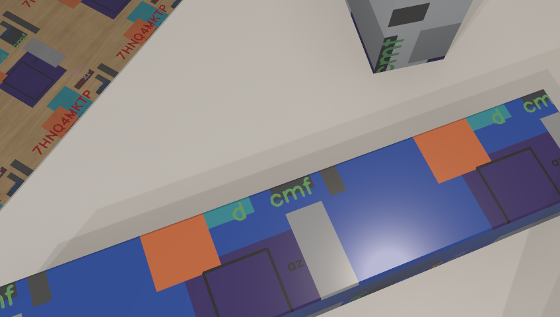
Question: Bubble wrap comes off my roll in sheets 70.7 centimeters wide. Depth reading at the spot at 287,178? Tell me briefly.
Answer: Maybe 24 centimeters.

